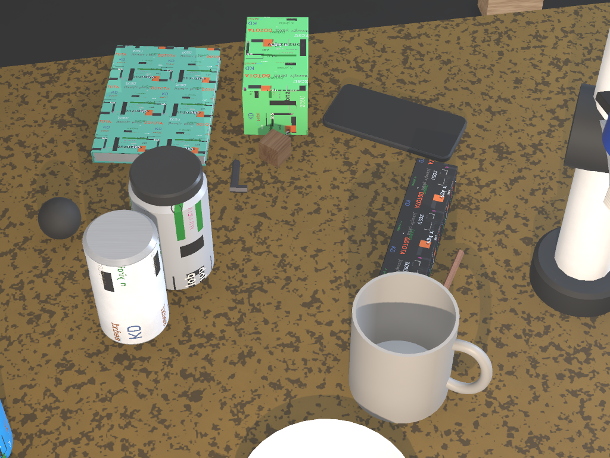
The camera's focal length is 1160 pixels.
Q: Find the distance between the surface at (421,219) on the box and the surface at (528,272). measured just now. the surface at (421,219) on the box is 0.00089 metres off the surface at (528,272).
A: That 0.00089 metres doesn't fit this picture. I'd estimate 0.119 metres.
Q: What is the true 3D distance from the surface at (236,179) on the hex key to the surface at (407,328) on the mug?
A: ~0.267 metres.
